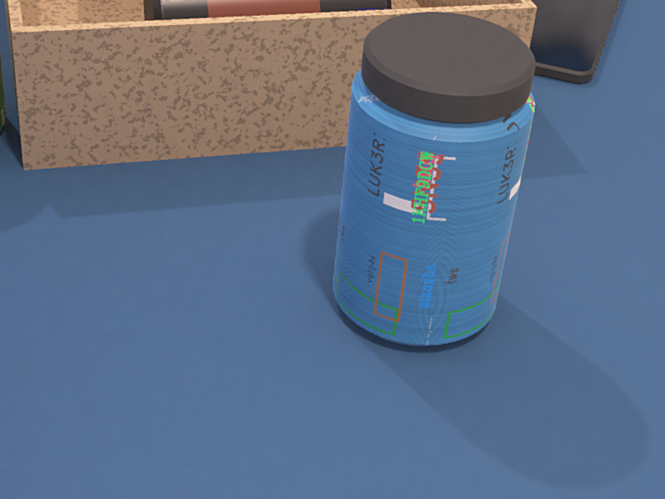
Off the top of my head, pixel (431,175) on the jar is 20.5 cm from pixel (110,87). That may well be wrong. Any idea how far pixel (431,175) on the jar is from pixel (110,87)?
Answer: 19.9 cm
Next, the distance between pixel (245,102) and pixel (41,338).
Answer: 17.2 cm
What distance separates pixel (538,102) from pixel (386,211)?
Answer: 24.9 cm
